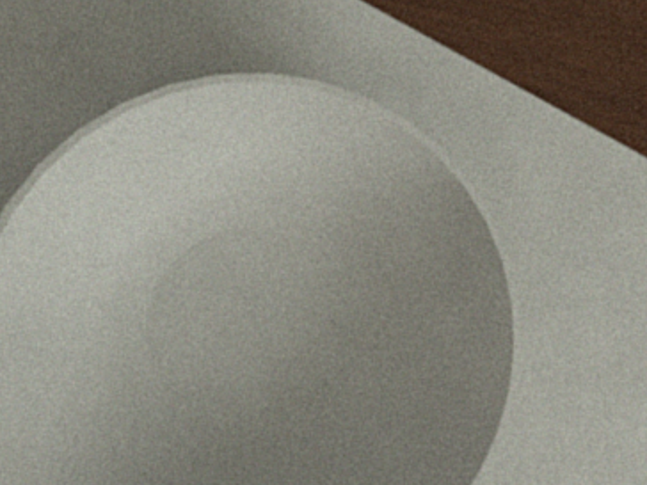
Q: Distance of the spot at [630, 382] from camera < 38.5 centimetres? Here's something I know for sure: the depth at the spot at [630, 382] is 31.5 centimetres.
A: Yep.
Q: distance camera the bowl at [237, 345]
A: It's 28.9 centimetres away.
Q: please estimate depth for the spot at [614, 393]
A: 31.4 centimetres from the camera.
